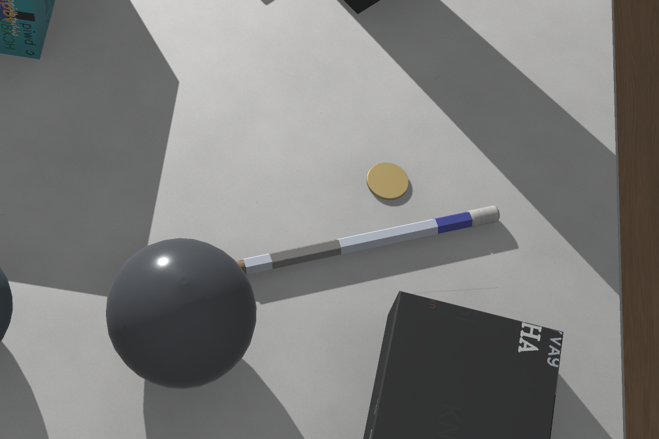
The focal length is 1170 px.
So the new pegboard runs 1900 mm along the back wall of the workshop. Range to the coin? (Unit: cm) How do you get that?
Actual size ≈ 2.1 cm
Endpoints: (367, 181), (408, 181)
Size in pixels = 408 - 367 = 41 px
Distance from the camera = focal length * actual size / size in pixels = 1170 * 2.1 / 41 = 59.9 cm
